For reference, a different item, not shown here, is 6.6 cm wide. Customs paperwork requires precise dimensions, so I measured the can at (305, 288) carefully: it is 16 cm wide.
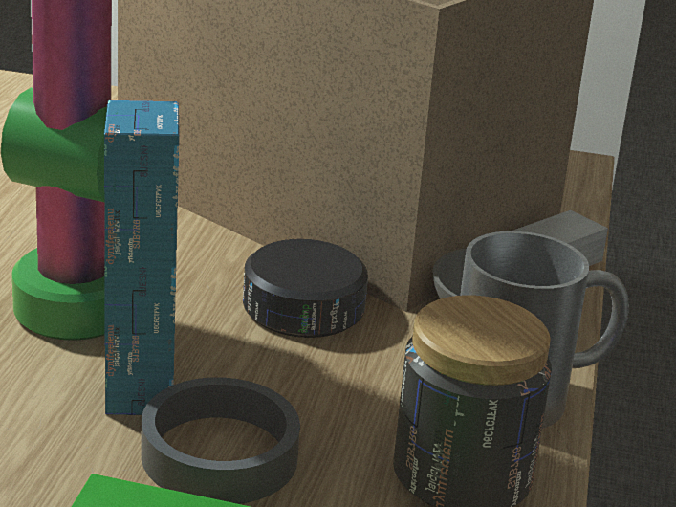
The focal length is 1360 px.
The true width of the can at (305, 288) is 16 cm.
